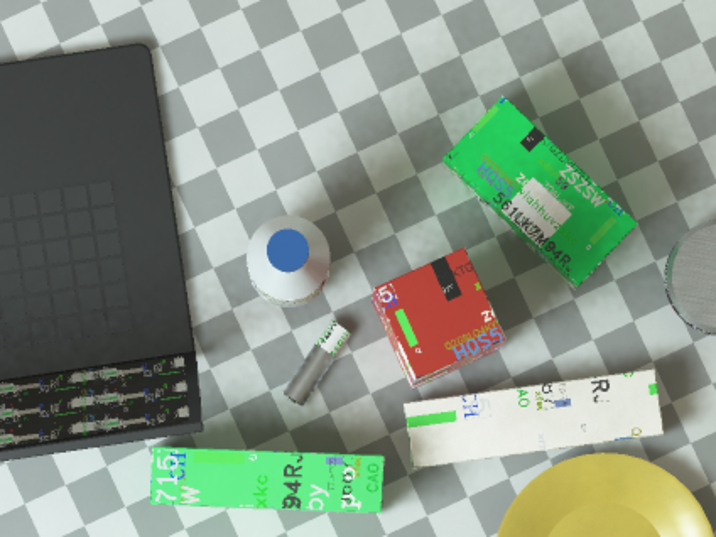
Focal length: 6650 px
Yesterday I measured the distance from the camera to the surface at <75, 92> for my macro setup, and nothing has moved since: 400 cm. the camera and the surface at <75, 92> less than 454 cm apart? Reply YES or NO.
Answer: YES.
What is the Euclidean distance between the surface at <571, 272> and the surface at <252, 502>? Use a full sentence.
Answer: Between the surface at <571, 272> and the surface at <252, 502>, the distance is 23 cm.
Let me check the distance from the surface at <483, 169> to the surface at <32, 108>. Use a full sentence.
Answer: Measured in 3D, the distance from the surface at <483, 169> to the surface at <32, 108> is 28 cm.
